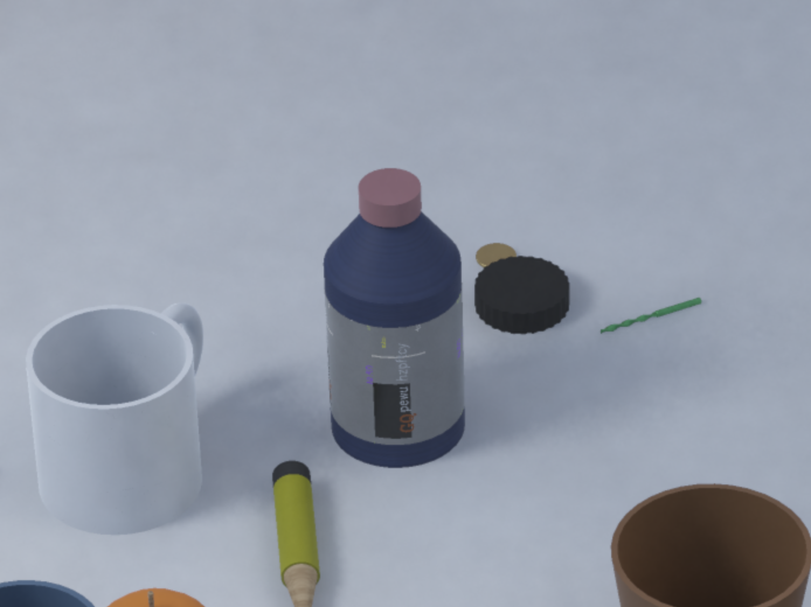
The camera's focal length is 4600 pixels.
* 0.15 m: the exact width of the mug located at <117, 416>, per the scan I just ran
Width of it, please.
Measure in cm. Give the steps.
Physical size ≈ 15.0 cm (as stated)
Answer: 15.0 cm
